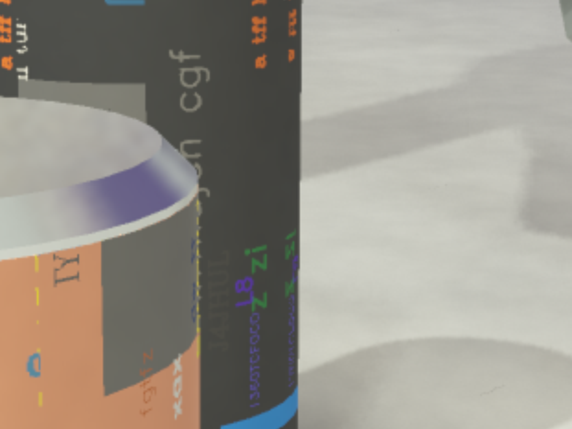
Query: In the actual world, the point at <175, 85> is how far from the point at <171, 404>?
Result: 132 mm
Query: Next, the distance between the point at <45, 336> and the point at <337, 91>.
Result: 746 mm
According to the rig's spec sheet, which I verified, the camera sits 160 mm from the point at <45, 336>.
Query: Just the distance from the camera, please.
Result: 160 mm
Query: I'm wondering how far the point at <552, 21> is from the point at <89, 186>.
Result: 1042 mm
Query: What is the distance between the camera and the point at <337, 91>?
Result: 879 mm
